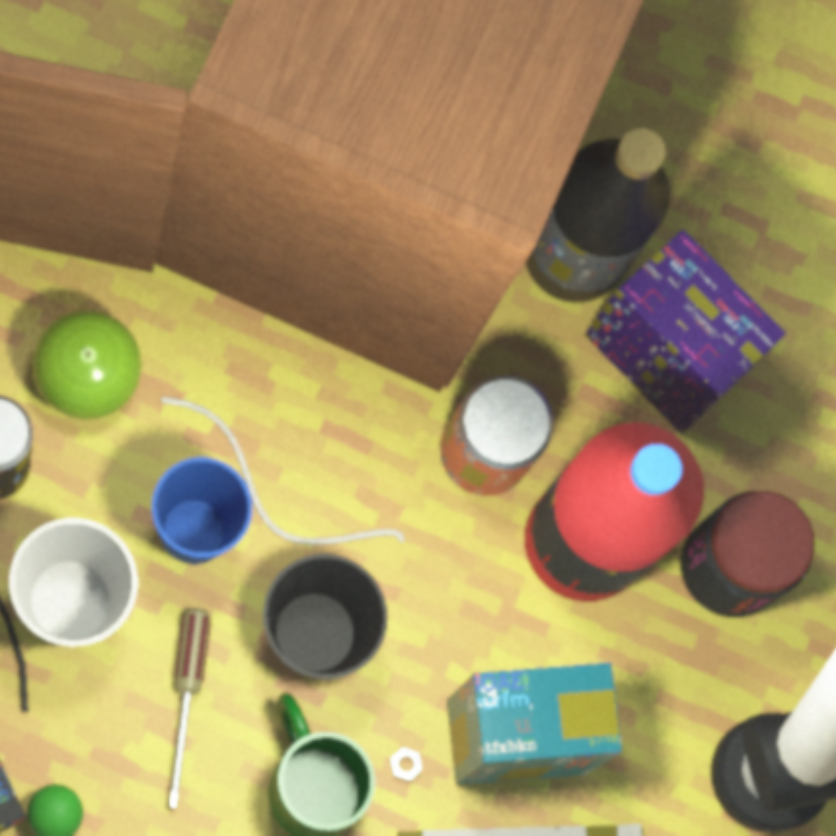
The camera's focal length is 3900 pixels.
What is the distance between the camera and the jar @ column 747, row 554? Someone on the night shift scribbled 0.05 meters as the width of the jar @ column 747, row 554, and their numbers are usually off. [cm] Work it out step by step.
Real size ≈ 7.3 cm
Opposite edges: (708, 514), (786, 592)
Size in pixels = √((786 - 708)² + (592 - 514)²) = 110 px
Depth = focal length × real size / size in pixels = 3900 × 7.3 / 110 = 258.8 cm
